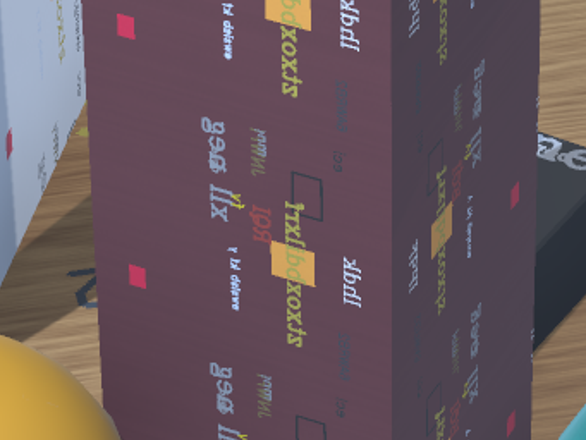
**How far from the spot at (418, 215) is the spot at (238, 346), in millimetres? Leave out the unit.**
50

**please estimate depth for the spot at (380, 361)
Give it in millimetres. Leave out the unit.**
844

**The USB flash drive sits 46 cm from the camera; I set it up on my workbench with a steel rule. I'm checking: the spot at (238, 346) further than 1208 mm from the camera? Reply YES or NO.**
NO

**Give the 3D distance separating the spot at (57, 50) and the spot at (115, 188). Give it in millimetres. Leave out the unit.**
176

